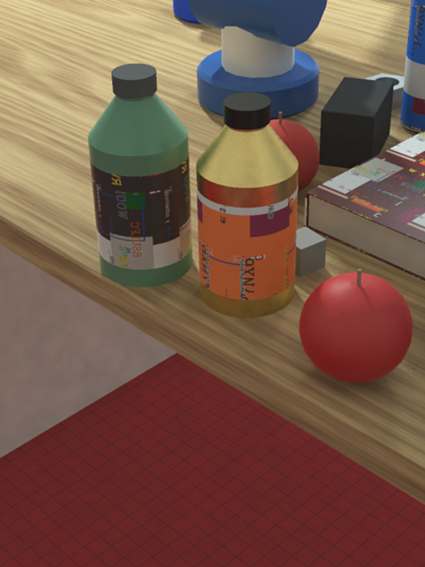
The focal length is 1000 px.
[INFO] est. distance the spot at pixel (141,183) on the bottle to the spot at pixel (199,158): 45 millimetres
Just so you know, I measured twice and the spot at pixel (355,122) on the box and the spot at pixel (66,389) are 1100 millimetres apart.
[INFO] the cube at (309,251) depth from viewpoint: 696 millimetres
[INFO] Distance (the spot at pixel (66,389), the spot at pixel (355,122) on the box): 1100 millimetres
